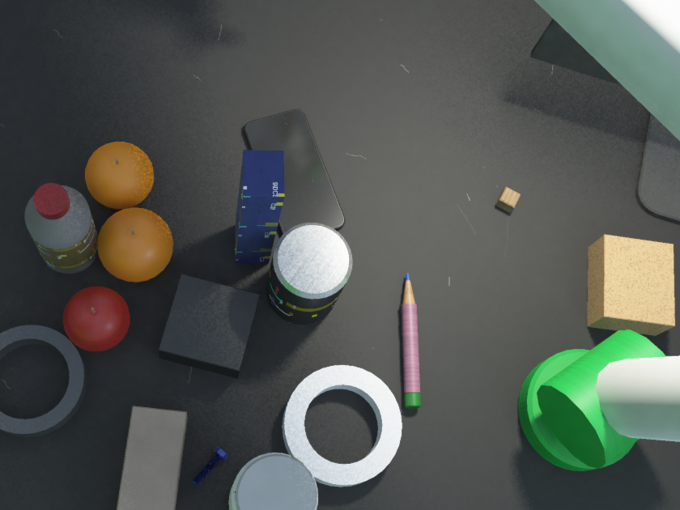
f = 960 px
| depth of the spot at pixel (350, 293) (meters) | 0.994 |
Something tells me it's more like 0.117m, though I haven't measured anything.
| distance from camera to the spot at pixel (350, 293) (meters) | 0.994 |
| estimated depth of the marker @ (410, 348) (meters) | 0.968 |
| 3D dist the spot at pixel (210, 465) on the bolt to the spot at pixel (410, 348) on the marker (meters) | 0.227 |
